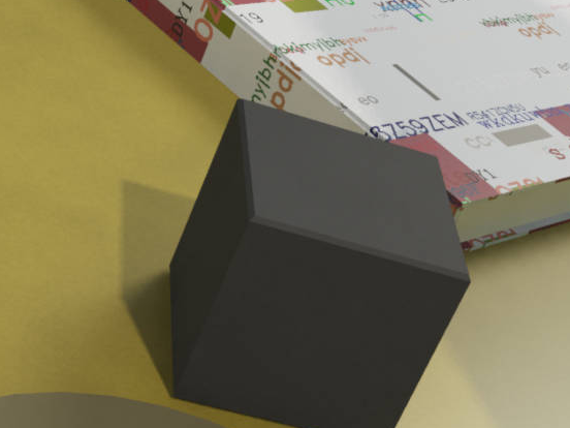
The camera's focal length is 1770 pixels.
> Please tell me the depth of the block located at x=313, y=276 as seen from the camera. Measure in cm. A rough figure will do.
27 cm
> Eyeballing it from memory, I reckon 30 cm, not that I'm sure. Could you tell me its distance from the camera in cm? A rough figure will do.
27 cm
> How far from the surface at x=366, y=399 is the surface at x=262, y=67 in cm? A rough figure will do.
10 cm
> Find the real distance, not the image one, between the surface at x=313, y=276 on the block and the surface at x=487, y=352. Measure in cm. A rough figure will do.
7 cm
